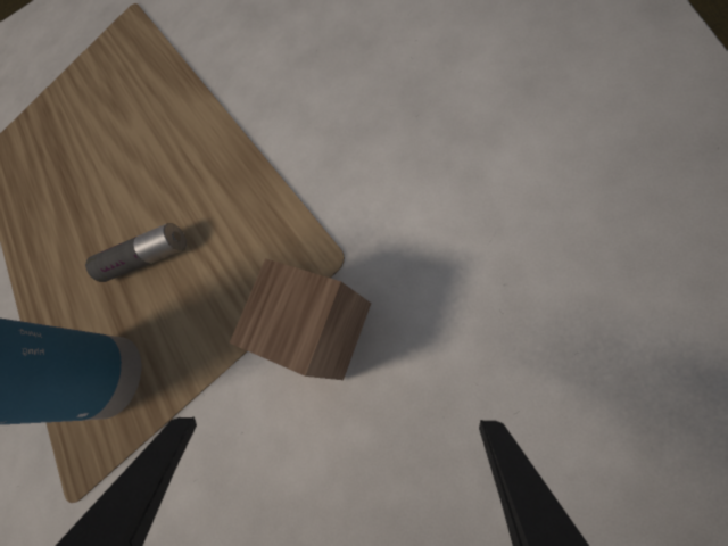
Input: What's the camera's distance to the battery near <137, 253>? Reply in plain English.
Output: The camera sees the battery near <137, 253> at a depth of 26.2 cm.
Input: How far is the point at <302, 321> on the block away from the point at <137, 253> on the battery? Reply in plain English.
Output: The distance from the point at <302, 321> on the block to the point at <137, 253> on the battery is 15.7 cm.
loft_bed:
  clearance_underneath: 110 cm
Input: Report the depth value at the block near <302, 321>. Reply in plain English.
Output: Along the camera's viewing axis, the block near <302, 321> is 17.5 cm out.
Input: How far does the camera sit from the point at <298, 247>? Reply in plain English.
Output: The point at <298, 247> is at a depth of 24.2 cm.
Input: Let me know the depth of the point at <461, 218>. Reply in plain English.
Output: Seen from the camera, the point at <461, 218> lies at a depth of 21.4 cm.
